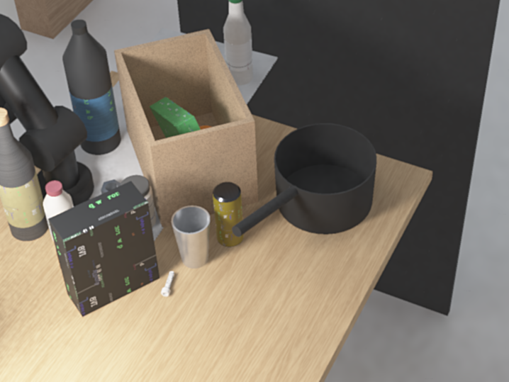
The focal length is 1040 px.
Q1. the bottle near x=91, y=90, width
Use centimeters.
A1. The bottle near x=91, y=90: about 9 cm.

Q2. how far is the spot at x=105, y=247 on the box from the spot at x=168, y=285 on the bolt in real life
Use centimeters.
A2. 17 cm

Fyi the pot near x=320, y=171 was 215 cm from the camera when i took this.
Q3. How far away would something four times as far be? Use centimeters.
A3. That comes to 860 cm.

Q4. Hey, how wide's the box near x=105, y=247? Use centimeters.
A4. 18 cm

